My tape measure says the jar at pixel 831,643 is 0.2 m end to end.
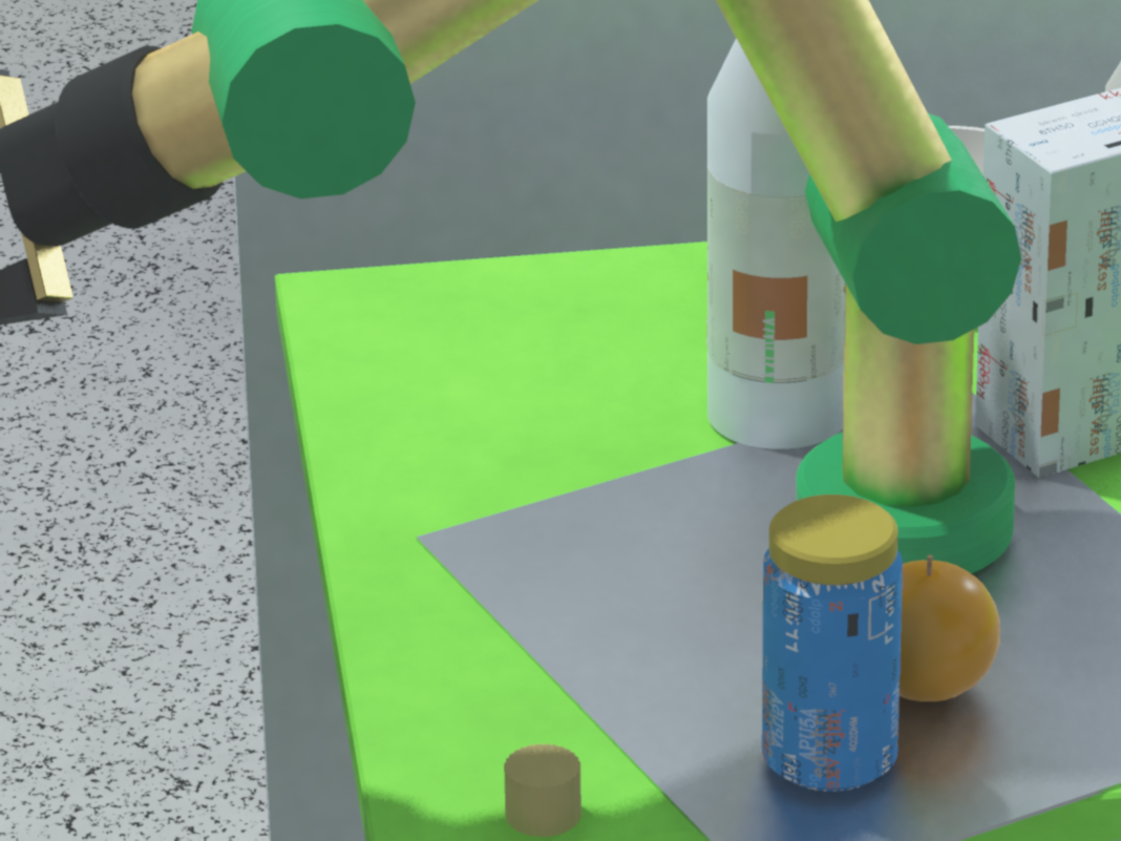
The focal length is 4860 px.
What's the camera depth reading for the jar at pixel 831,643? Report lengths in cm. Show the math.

True span = 20.0 cm, as given
Edge pixels: (829, 791), (833, 495)
Apparent span = √((833 − 829)² + (791 − 495)²) = 296 px
Depth = focal length × true span / apparent span = 4860 × 20.0 / 296 = 328.4 cm
